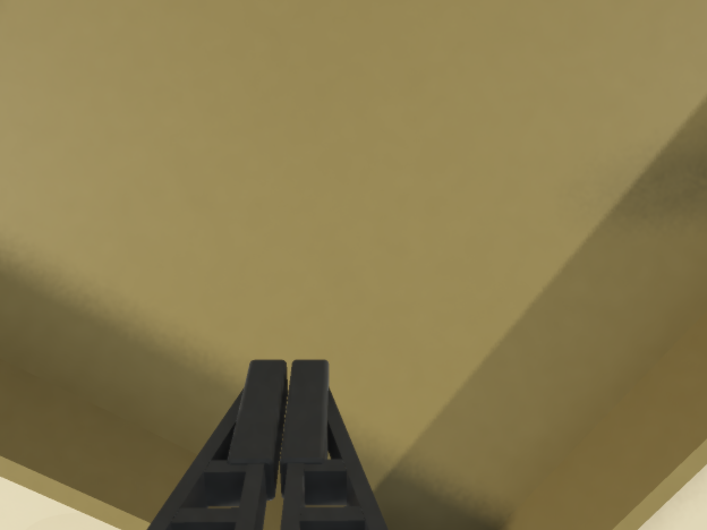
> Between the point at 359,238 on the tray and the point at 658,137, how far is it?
0.084 m or so.
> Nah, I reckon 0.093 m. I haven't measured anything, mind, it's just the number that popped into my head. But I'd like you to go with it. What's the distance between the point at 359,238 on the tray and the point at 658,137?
Straight line: 0.084 m.
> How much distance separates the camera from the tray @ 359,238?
Estimated at 0.178 m.
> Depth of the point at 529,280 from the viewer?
Maybe 0.185 m.
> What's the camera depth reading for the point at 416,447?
It's about 0.207 m away.
